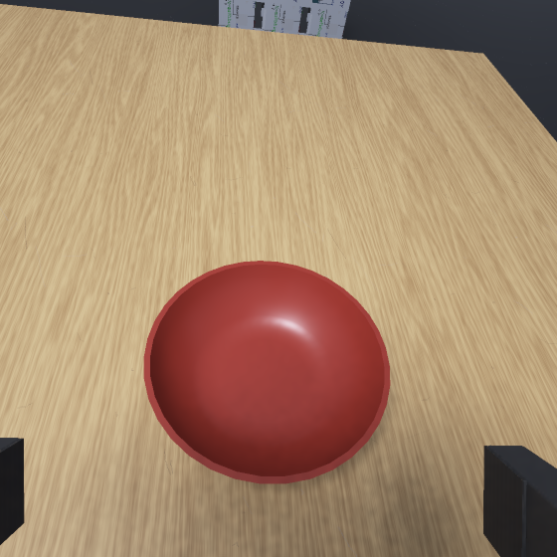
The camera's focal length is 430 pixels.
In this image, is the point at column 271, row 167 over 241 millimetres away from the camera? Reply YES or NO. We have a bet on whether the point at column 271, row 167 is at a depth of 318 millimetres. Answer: YES
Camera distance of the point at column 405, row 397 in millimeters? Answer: The camera is 248 millimetres from the point at column 405, row 397.
